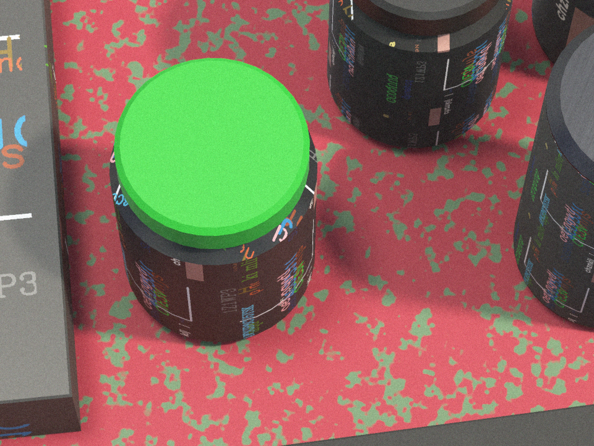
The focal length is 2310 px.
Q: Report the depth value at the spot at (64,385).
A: 77.2 cm
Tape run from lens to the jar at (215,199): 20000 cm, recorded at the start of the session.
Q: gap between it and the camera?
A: It looks closer to 73.4 cm, so I'd double-check that 20000 cm.
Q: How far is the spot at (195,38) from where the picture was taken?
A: 86.7 cm
